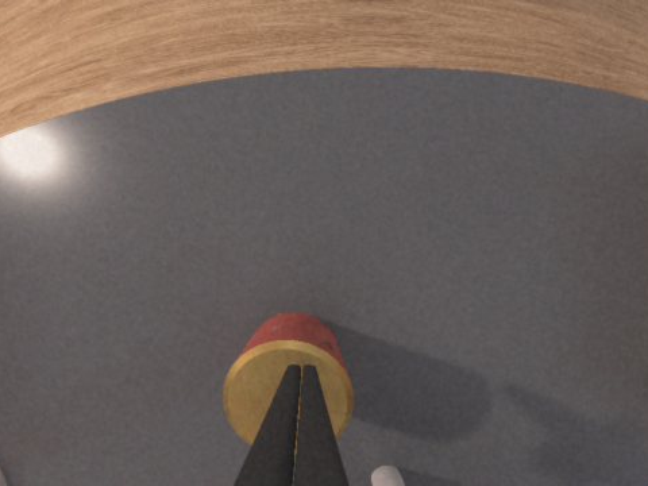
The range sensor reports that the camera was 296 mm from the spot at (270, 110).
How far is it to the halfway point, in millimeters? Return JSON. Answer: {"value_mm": 148}
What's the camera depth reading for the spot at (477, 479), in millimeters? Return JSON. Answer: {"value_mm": 289}
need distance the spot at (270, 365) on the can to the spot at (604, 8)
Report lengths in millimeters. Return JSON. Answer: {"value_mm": 2432}
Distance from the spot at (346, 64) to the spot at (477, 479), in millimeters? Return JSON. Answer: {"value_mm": 1240}
